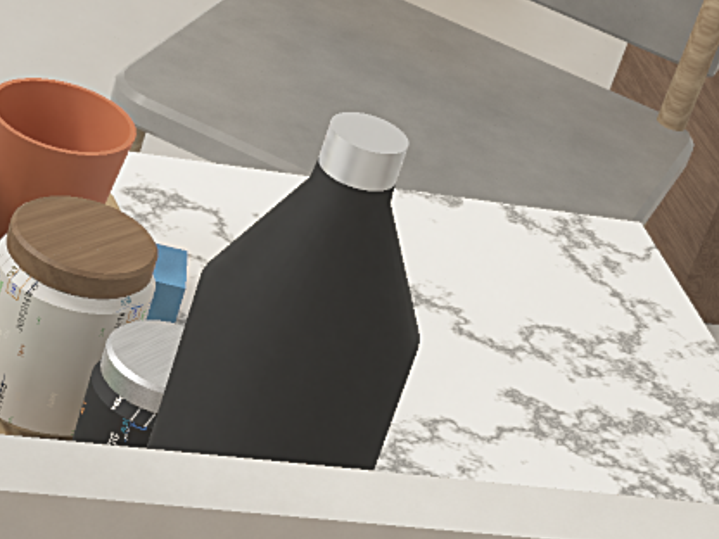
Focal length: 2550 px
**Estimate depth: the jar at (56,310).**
1.22 m.

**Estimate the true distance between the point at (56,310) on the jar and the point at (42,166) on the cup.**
0.13 m.

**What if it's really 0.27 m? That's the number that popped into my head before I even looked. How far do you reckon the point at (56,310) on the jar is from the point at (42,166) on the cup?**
0.13 m.

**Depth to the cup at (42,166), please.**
1.32 m.

